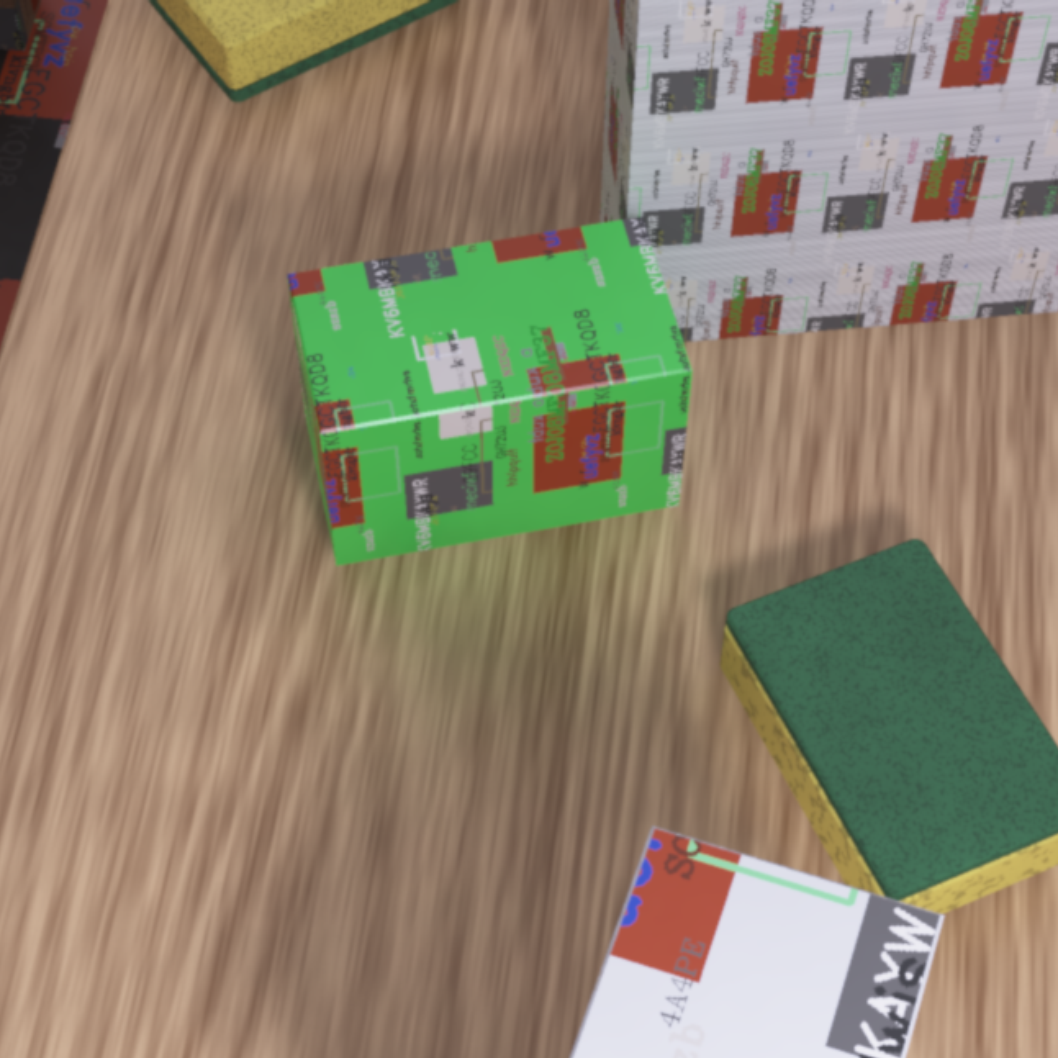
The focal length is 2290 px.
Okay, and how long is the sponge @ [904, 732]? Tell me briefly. 11.1 centimetres end to end.
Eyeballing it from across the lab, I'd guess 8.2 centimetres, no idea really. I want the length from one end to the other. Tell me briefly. 11.1 centimetres end to end.
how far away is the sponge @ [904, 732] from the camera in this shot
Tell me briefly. 68.1 centimetres from the camera.
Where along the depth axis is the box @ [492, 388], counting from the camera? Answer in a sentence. It's about 69.8 centimetres away.
